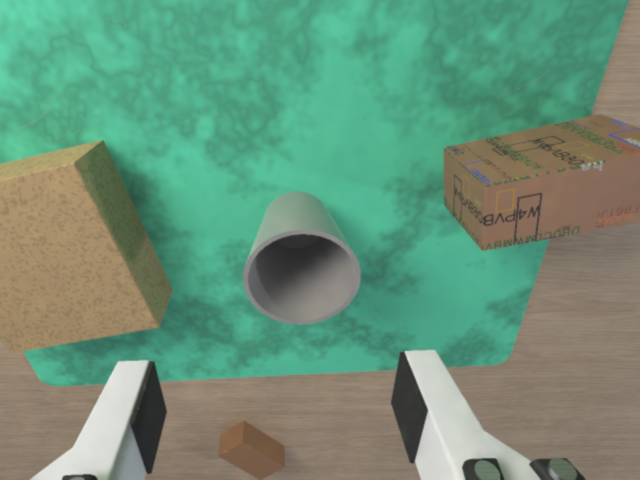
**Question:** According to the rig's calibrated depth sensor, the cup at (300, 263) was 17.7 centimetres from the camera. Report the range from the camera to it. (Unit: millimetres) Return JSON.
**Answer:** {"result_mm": 177}

